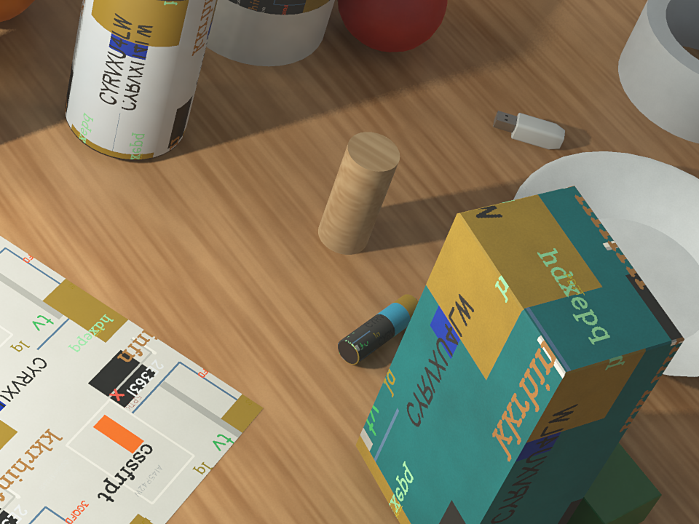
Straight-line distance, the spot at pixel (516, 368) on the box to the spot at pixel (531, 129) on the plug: 12.8 inches.
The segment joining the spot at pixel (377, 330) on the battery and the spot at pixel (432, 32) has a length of 8.7 inches.
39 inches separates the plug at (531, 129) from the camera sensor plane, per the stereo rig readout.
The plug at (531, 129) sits 39 inches from the camera.
